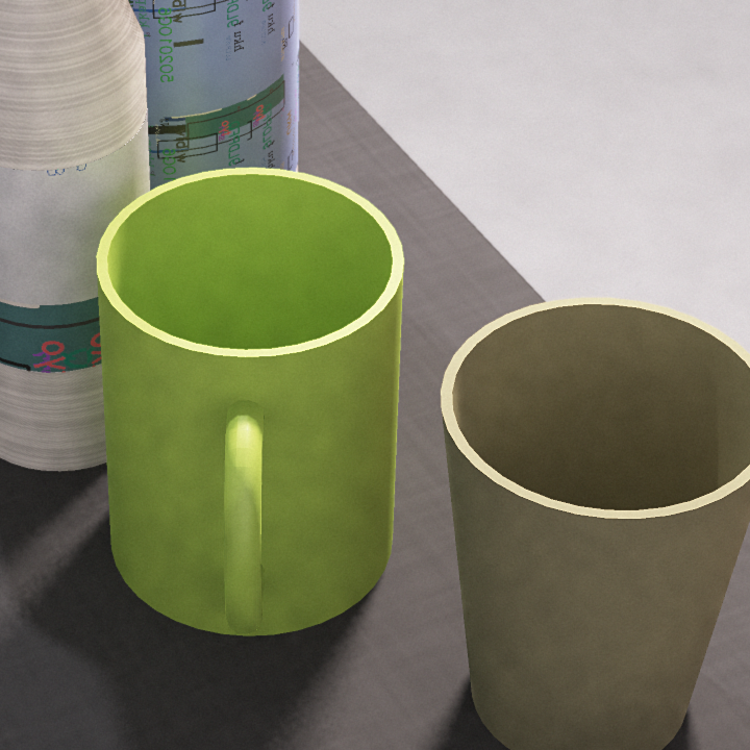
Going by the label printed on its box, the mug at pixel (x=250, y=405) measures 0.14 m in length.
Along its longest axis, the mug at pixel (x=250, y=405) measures 0.14 m.
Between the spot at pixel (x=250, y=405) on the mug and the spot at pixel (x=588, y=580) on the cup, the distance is 0.11 m.
